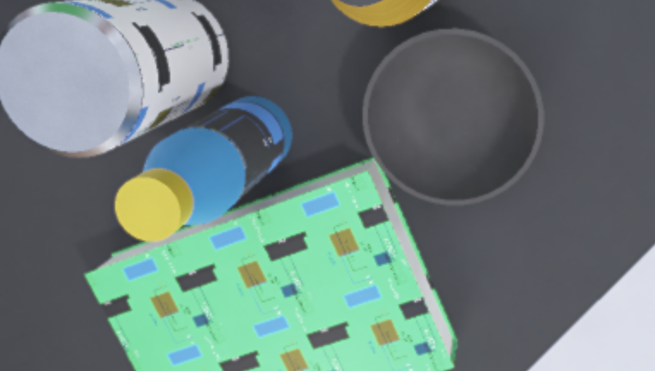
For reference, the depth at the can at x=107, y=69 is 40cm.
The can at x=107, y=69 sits 40cm from the camera.
